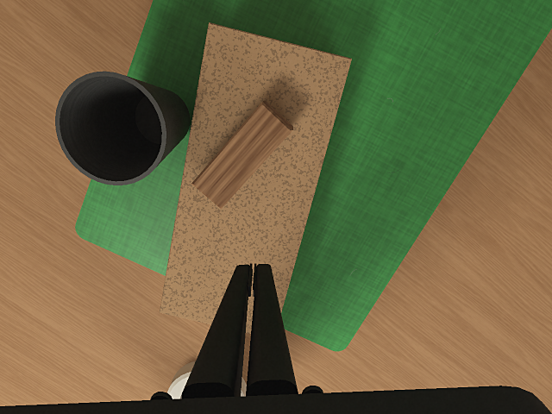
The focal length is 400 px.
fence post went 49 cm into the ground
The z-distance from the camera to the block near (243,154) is 27 cm.
